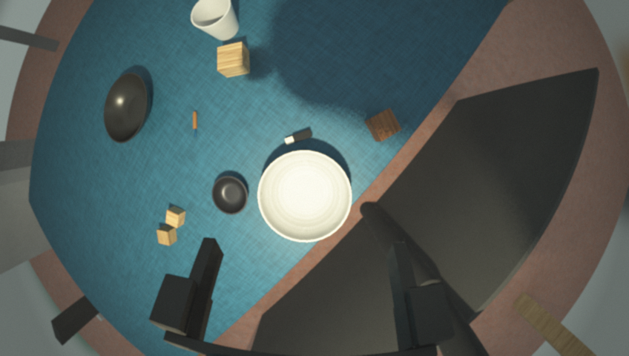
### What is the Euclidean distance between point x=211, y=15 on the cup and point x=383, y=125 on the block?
41.3 cm

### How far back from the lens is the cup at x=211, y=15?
35.6 cm

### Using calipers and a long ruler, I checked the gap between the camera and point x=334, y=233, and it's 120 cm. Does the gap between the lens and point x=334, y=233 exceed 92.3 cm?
Yes

